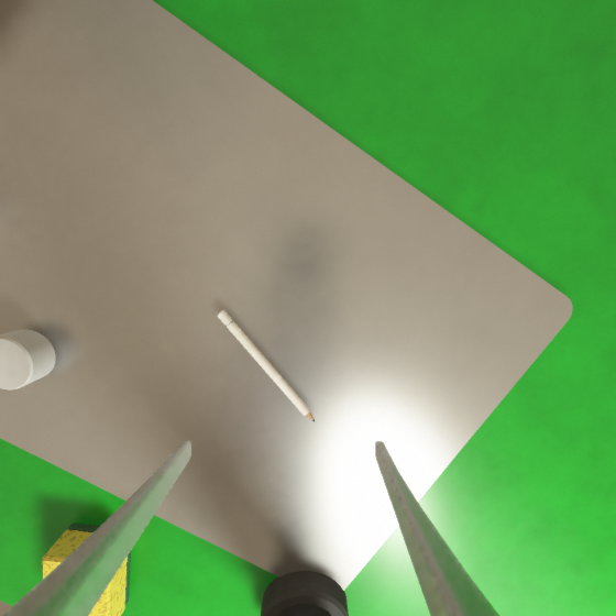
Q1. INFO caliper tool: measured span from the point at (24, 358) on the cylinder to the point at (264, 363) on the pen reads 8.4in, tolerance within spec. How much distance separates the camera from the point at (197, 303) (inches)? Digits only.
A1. 11.1

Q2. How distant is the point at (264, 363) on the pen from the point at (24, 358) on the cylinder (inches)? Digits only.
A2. 8.4

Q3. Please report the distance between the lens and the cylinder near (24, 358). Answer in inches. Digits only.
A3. 10.3

